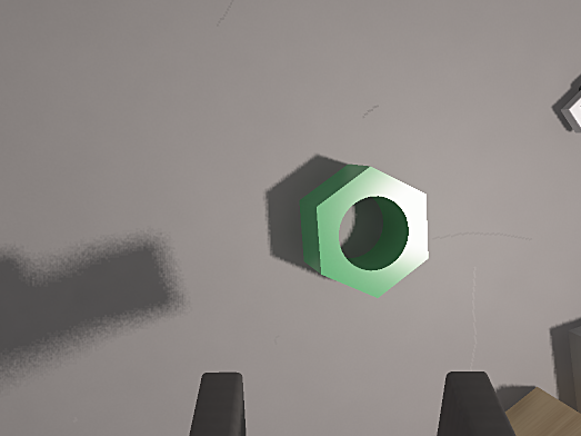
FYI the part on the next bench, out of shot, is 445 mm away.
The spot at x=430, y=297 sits 210 mm from the camera.
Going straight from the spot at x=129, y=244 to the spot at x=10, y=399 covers 64 mm.
